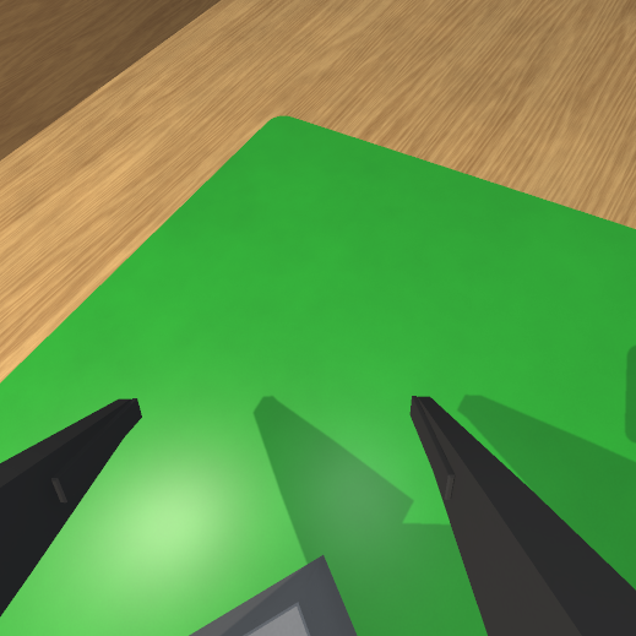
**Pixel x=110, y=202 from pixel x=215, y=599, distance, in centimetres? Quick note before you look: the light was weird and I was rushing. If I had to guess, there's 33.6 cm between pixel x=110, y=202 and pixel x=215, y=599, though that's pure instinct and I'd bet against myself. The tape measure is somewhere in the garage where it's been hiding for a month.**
28.1cm

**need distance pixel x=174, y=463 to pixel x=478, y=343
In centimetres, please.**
17.2cm

